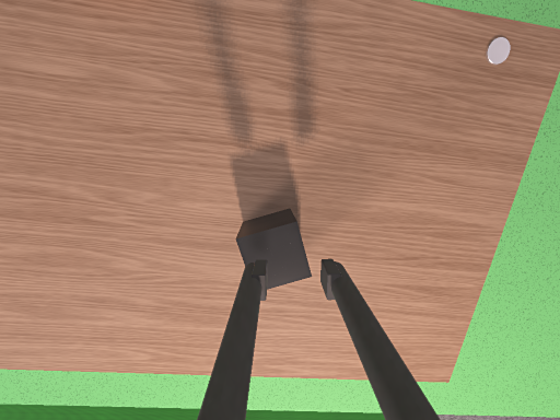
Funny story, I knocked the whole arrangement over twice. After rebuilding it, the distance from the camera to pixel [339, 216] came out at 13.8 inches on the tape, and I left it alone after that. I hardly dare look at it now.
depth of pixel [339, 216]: 13.8 inches
